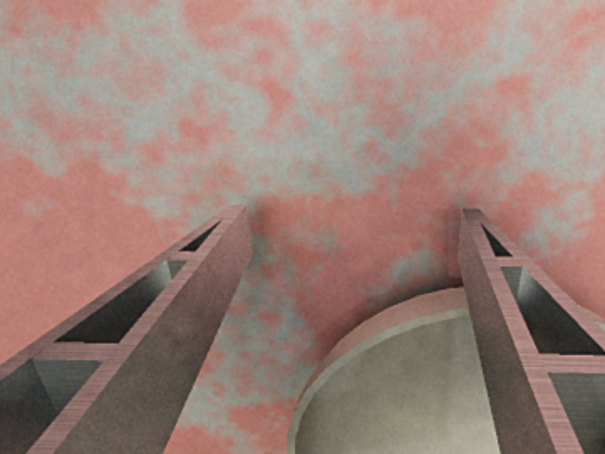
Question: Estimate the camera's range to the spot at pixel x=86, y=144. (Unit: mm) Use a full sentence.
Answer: The spot at pixel x=86, y=144 sits 143 millimetres from the camera.

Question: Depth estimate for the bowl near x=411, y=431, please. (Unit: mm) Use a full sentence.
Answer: Relative to the camera, the bowl near x=411, y=431 sits at a depth of 196 millimetres.

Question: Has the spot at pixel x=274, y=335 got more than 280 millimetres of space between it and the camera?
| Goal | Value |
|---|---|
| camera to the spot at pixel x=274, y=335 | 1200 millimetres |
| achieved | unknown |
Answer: No

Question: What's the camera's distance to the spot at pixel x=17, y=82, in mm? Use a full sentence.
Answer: The z-distance from the camera to the spot at pixel x=17, y=82 is 135 millimetres.

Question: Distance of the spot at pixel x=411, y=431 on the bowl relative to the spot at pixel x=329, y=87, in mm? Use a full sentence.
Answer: The 3D distance between the spot at pixel x=411, y=431 on the bowl and the spot at pixel x=329, y=87 comes to 159 millimetres.

